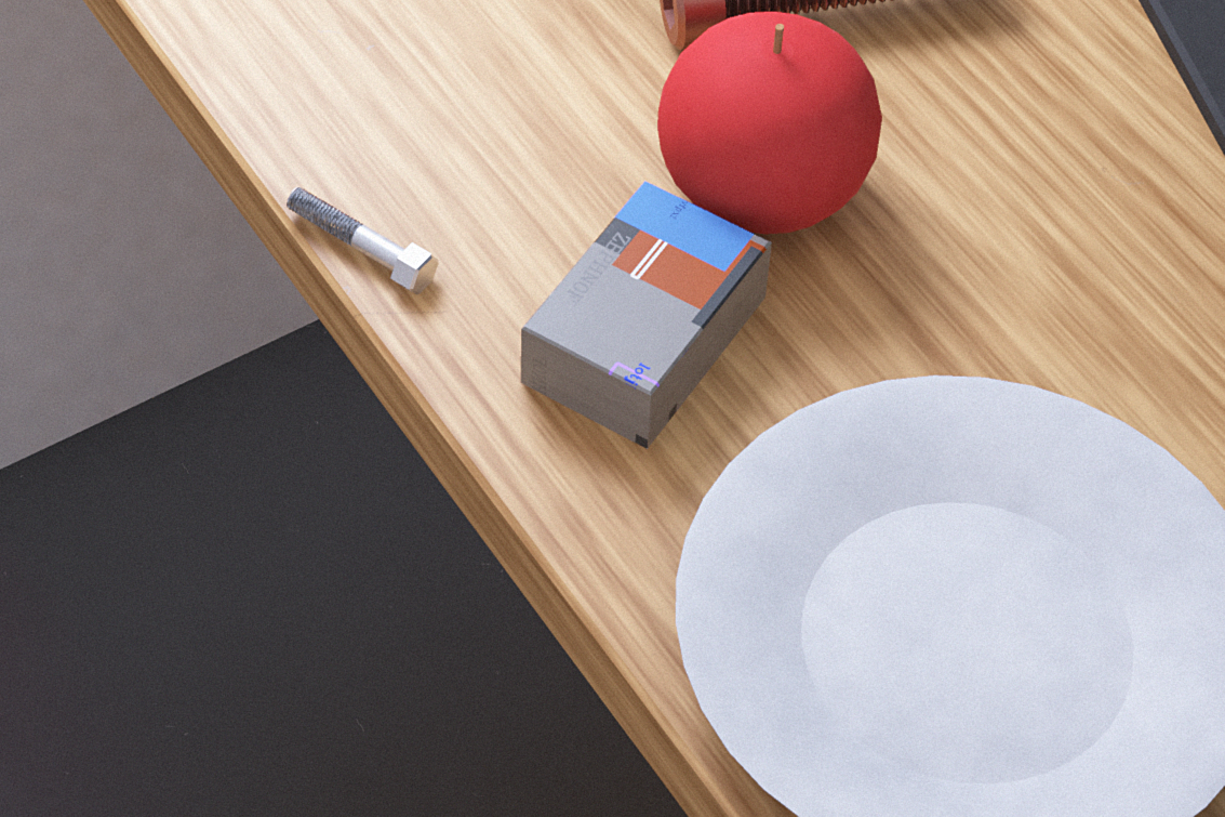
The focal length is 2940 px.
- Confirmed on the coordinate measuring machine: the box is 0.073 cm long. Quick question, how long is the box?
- Roughly 0.073m. The 0.073 cm figure must have the wrong number or unit.
